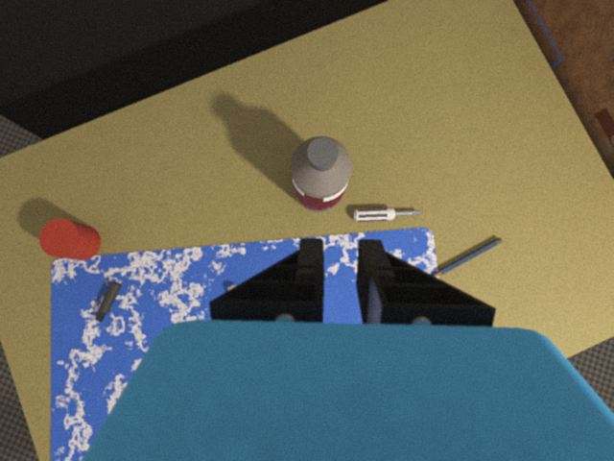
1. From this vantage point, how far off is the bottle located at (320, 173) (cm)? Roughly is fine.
I'd say 42 cm.
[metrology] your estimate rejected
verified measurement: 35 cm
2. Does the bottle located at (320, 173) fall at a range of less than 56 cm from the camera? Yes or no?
Yes
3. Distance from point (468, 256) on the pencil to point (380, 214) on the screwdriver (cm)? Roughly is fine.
10 cm
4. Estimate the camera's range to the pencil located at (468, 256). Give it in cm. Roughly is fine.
Depth: 43 cm.
